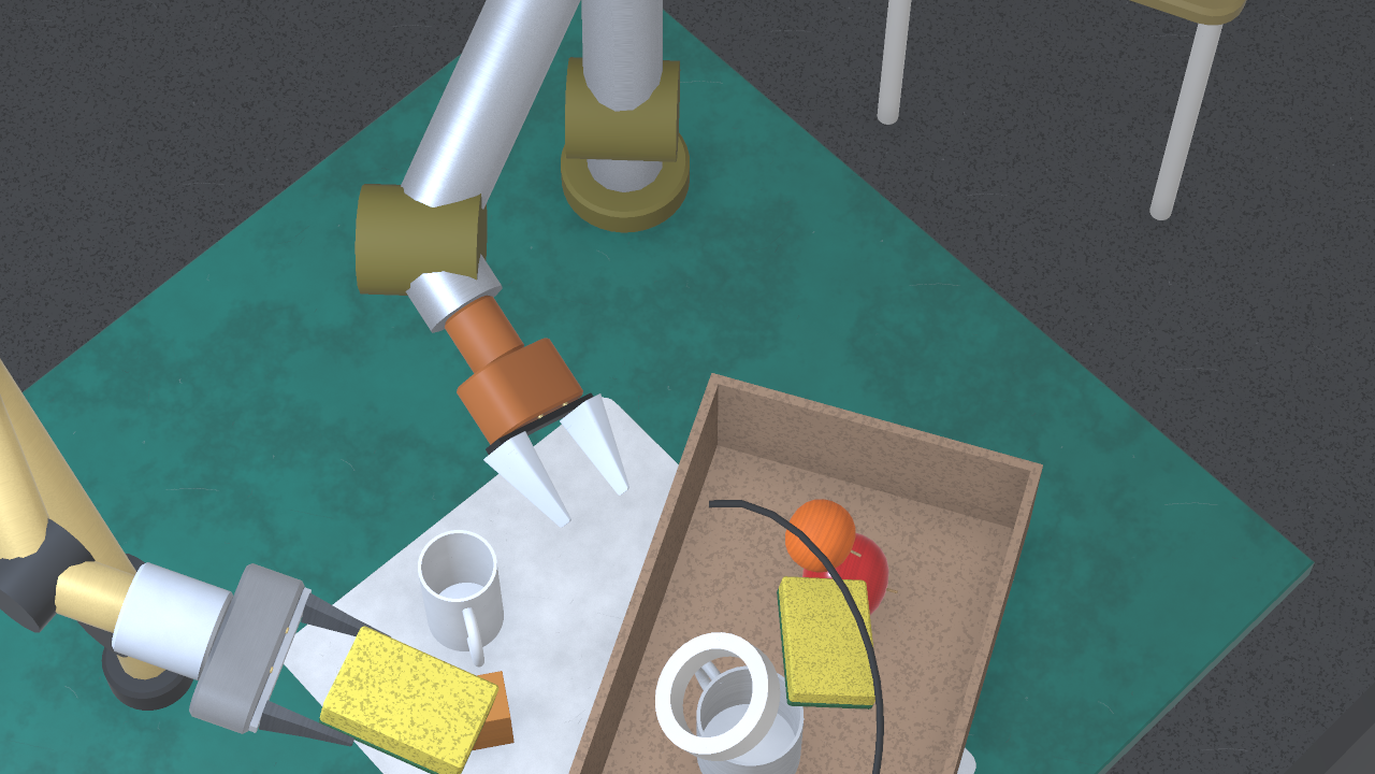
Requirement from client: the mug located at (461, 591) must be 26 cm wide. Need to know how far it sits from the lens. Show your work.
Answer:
True size ≈ 6.6 cm
Endpoints: (424, 604), (501, 593)
Size in pixels = √((501 - 424)² + (604 - 593)²) = 78 px
Focal length ≈ 2920 px
Distance = focal length · true size / size in pixels = 2920 · 6.6 / 78 = 247.1 cm
